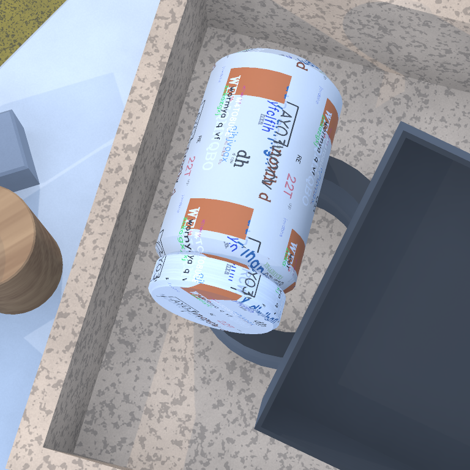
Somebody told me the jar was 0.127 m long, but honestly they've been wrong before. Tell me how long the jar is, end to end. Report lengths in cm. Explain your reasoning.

Depth ≈ 41.0 cm
Endpoints: (209, 326), (281, 51)
Apparent size = √((281 - 209)² + (326 - 51)²) = 284 px
Focal length ≈ 960 px
Actual size = depth × apparent size / focal length = 41.0 × 284 / 960 = 12.1 cm
